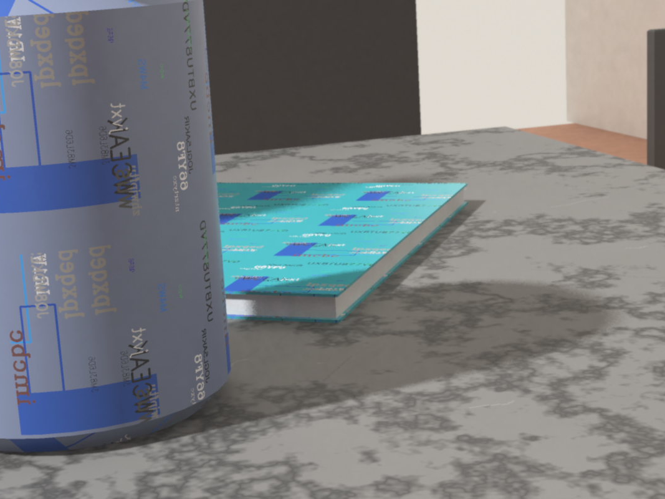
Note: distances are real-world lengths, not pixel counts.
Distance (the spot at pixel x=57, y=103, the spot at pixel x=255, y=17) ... 706 millimetres
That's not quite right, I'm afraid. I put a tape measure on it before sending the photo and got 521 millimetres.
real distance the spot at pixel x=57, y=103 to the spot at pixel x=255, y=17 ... 521 millimetres
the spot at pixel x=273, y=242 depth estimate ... 384 millimetres
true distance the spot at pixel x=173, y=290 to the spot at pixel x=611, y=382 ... 92 millimetres
